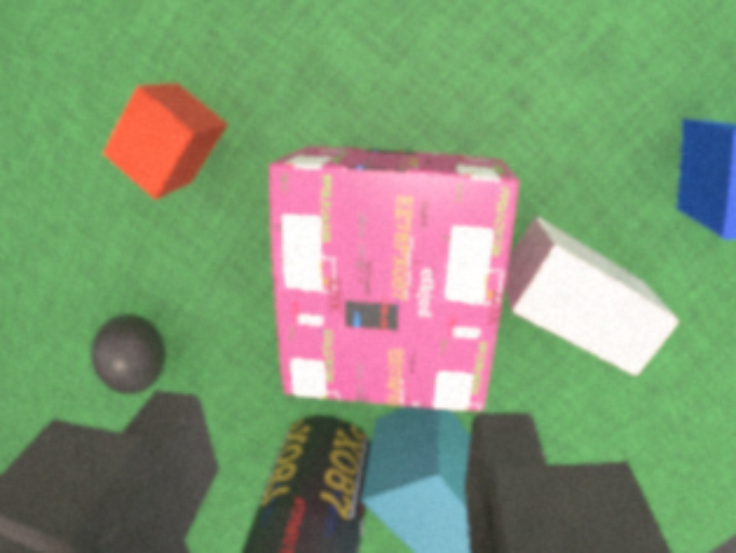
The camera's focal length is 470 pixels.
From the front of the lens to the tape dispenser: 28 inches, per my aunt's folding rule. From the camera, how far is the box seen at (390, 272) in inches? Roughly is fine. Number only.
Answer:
6
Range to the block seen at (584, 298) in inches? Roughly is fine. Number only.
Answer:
6
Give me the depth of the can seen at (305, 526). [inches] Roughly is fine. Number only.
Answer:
7
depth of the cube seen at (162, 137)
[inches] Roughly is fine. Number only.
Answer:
7
